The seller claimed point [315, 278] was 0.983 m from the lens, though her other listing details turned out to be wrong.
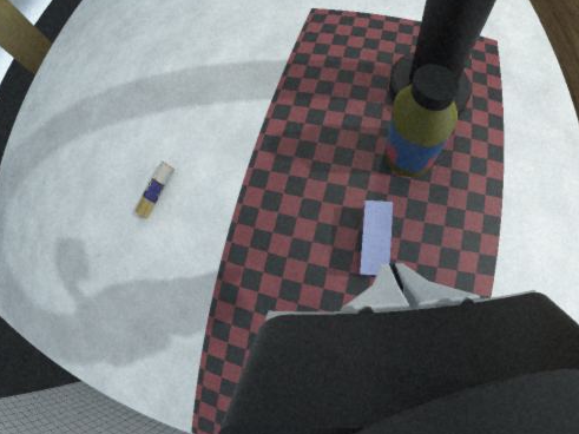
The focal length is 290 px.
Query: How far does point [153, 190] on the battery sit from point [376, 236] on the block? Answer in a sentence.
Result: The segment joining point [376, 236] on the block and point [153, 190] on the battery has a length of 0.24 m.
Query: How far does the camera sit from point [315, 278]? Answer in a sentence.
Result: The distance from the camera to point [315, 278] is 0.263 m.
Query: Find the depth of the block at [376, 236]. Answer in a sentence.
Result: The distance from the camera to the block at [376, 236] is 0.23 m.
